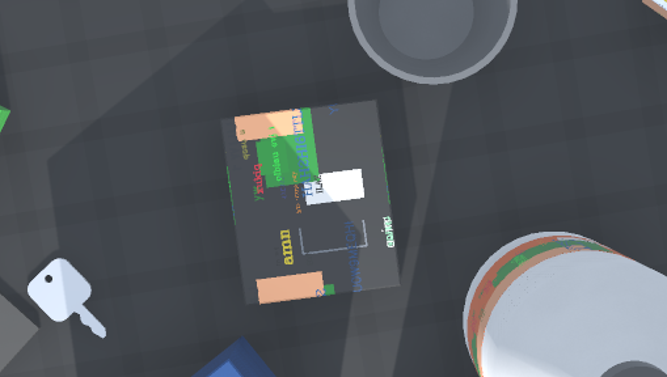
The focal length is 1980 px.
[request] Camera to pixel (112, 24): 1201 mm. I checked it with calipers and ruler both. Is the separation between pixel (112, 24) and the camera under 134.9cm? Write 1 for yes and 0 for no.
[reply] 1
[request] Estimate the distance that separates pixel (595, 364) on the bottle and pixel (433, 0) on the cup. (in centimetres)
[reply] 39.6cm.
